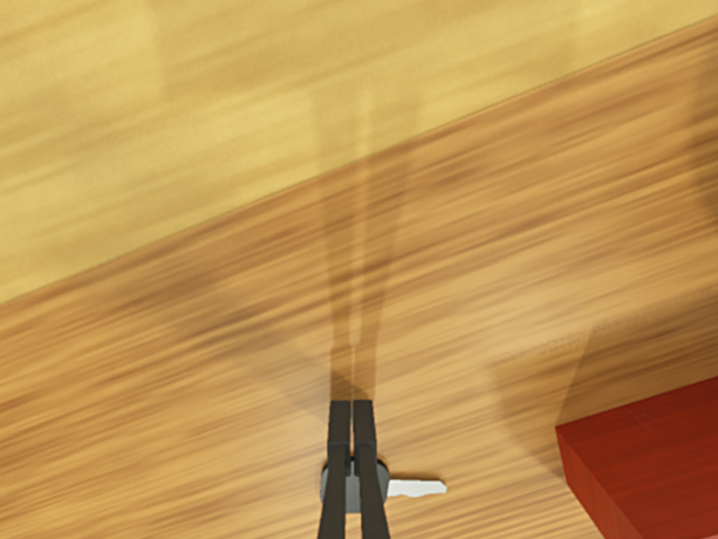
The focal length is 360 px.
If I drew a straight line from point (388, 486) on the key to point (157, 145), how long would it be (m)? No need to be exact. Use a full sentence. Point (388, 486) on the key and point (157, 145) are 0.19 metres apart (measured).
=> Between point (388, 486) on the key and point (157, 145), the distance is 0.19 metres.
